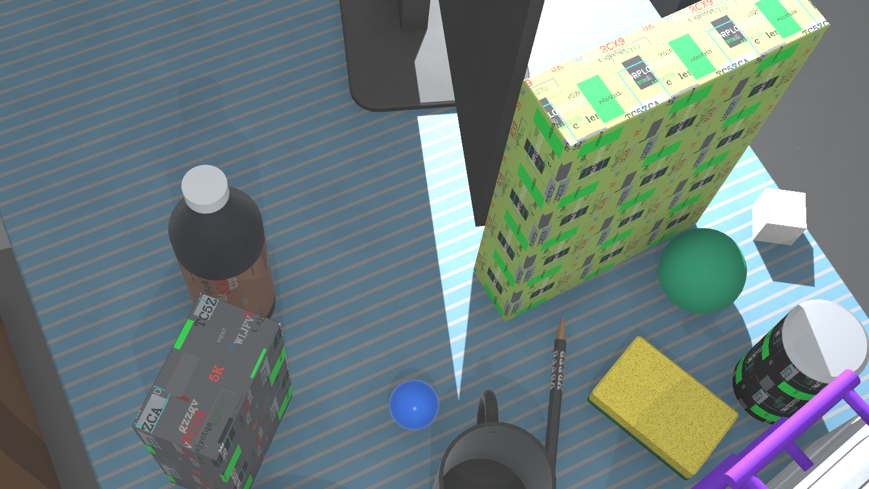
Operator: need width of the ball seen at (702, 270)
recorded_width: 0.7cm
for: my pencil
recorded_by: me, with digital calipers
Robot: Around 7.1cm
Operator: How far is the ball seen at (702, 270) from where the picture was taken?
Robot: Around 85.2cm
